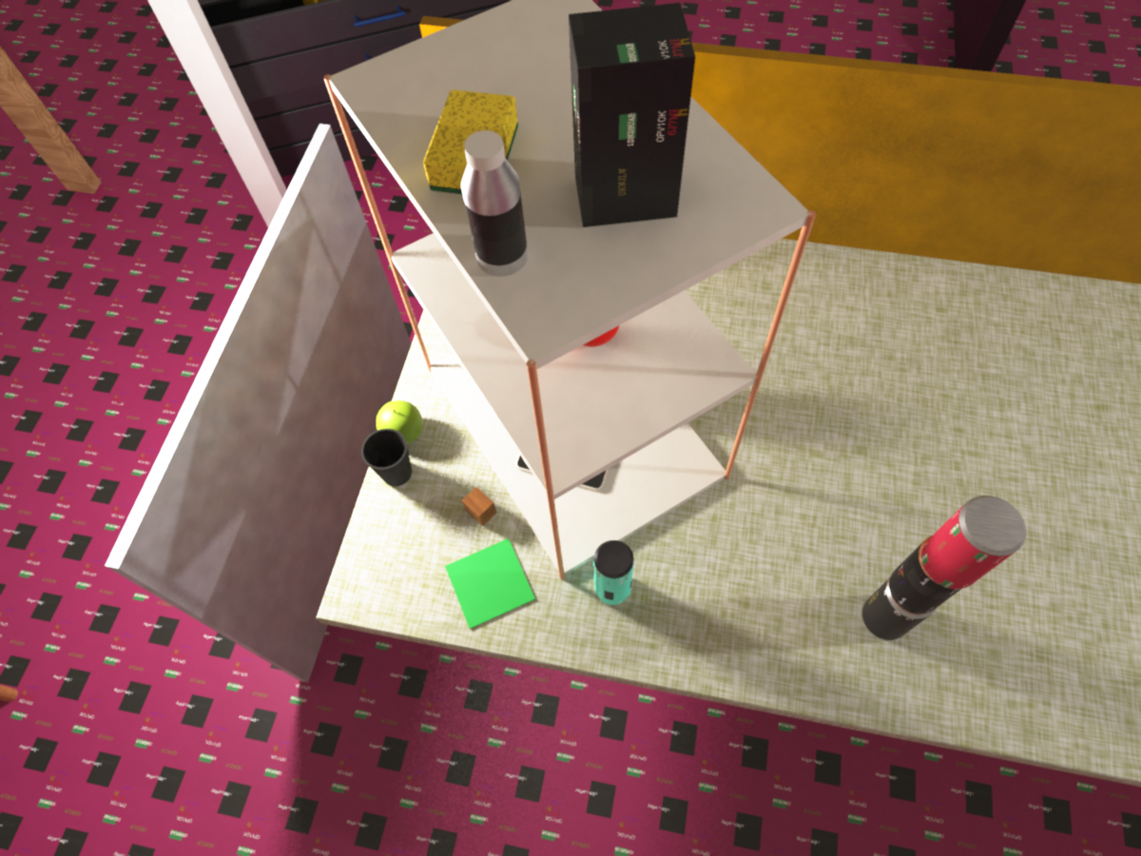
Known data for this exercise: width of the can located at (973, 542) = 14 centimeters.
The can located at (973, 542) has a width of 14 centimeters.
